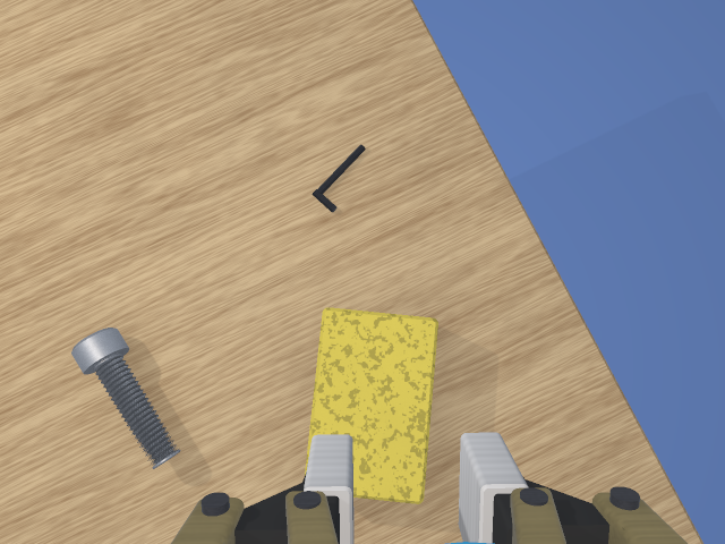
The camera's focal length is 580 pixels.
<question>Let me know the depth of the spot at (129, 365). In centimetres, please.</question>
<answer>38.9 centimetres</answer>
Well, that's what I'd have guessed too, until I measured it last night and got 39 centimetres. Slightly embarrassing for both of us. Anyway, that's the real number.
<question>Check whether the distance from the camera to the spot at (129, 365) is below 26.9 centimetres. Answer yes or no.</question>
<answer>no</answer>
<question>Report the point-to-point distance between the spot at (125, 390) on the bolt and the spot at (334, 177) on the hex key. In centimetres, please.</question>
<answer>19.6 centimetres</answer>
